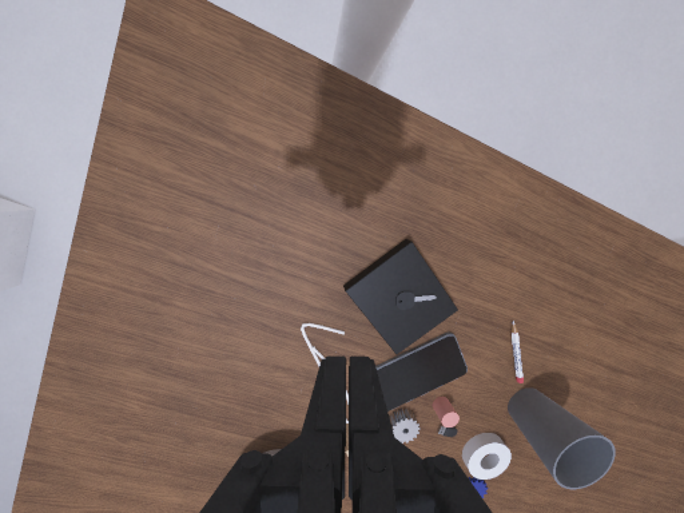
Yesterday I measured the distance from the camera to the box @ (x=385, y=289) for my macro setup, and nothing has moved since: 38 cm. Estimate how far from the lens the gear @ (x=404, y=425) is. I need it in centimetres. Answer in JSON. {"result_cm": 44.2}
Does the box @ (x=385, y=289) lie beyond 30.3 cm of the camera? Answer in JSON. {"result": true}
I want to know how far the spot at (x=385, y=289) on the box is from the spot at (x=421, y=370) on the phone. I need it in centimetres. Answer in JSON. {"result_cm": 16.1}
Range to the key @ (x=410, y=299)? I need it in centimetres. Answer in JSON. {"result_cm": 38.4}
